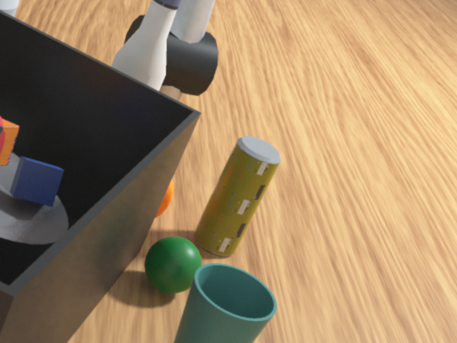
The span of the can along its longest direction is 6 in.
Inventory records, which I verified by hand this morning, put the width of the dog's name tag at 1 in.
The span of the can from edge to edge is 2 in.
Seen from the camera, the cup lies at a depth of 26 in.
